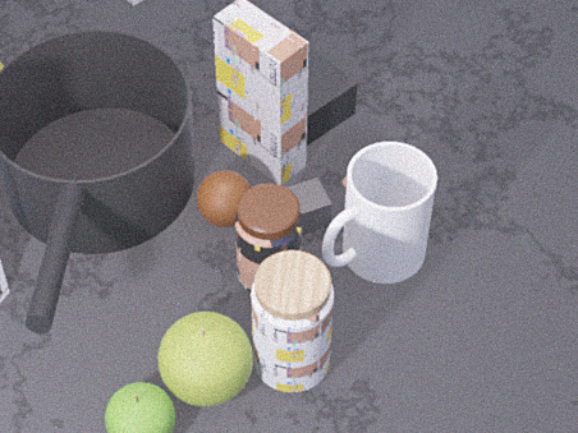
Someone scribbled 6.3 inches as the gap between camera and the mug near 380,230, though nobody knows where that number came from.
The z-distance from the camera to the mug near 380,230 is 44.6 inches.
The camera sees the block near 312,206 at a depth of 47.6 inches.
